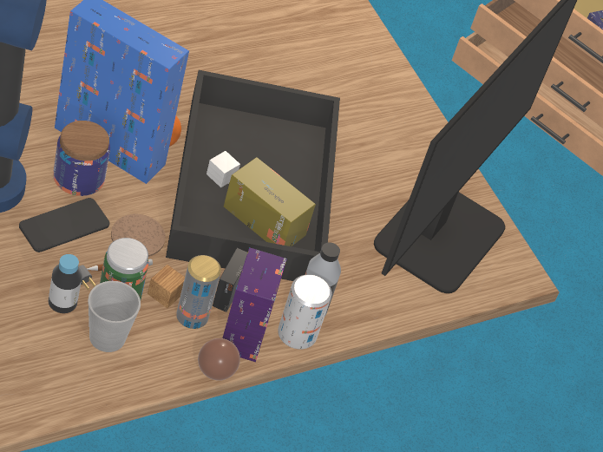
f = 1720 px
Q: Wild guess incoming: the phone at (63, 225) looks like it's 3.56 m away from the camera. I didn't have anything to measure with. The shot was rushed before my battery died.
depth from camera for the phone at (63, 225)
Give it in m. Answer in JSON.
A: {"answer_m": 2.87}
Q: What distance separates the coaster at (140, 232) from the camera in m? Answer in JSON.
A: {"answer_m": 2.9}
